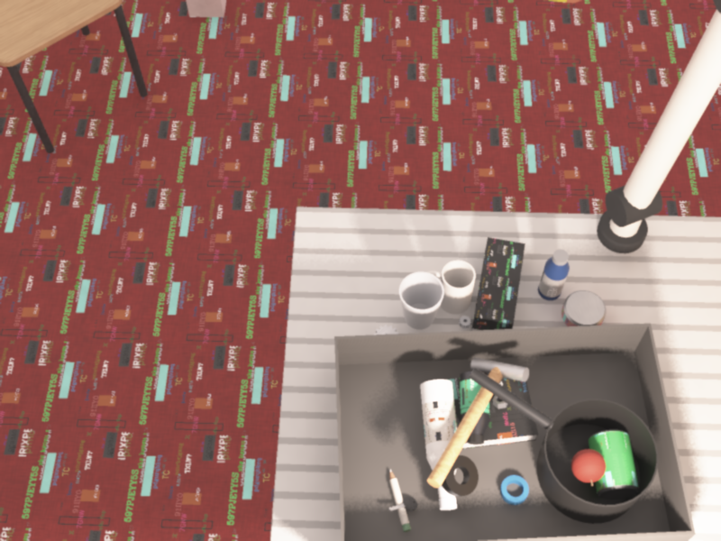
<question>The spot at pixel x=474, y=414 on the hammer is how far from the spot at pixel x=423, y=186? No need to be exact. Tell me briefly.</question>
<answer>Roughly 5 feet.</answer>
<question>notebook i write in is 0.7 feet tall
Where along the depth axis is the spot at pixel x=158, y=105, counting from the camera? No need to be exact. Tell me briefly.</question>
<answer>Looks like 11 feet.</answer>
